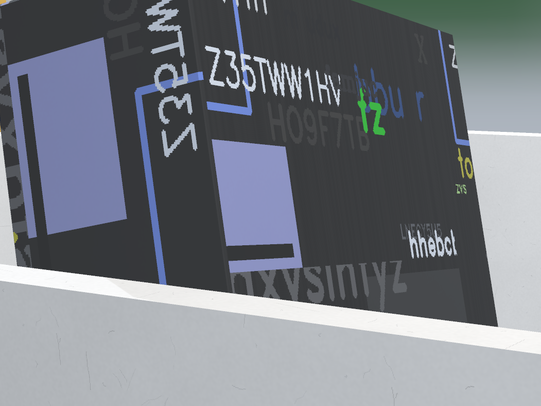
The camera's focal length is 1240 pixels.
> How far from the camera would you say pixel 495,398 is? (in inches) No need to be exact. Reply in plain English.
7 inches or so.
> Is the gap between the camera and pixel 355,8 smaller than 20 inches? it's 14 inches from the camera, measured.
yes
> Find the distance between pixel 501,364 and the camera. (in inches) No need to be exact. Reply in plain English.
The camera is 7 inches from pixel 501,364.
